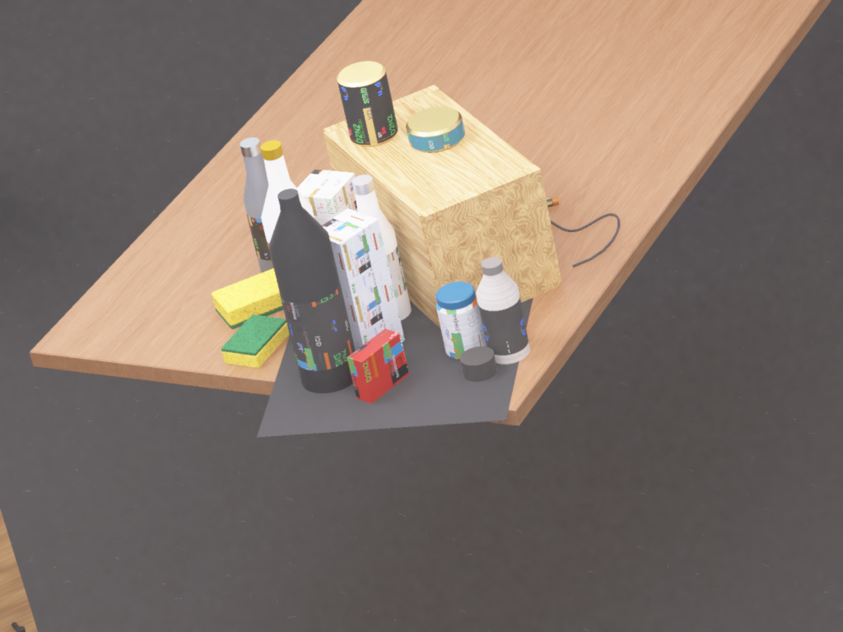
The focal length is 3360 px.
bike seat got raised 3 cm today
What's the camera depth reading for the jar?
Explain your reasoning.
Physical span ≈ 10.0 cm
Endpoints: (452, 282), (466, 350)
Span in pixels = √((466 − 452)² + (350 − 282)²) = 69 px
Depth = focal length × physical span ÷ span in pixels = 3360 × 10.0 ÷ 69 = 487.0 cm
